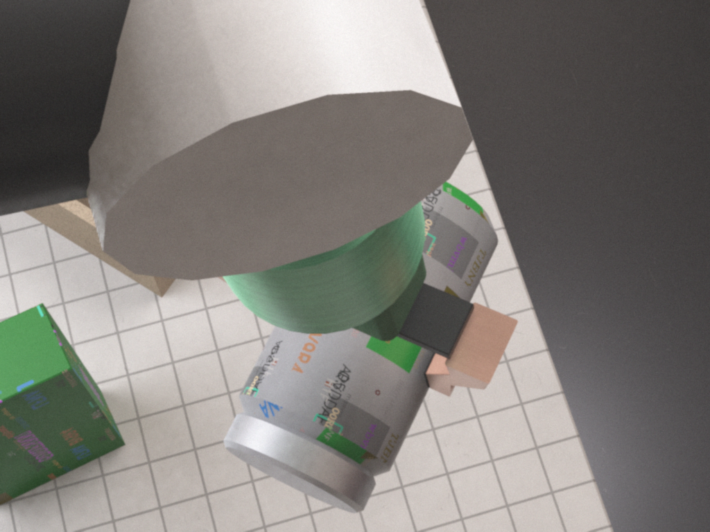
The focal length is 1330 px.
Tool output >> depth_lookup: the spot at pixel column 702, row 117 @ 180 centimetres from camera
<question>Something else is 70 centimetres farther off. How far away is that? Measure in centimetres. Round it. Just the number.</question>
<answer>250</answer>
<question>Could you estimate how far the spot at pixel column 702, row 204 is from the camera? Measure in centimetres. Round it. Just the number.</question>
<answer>176</answer>
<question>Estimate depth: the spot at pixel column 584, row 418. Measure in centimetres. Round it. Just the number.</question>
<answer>165</answer>
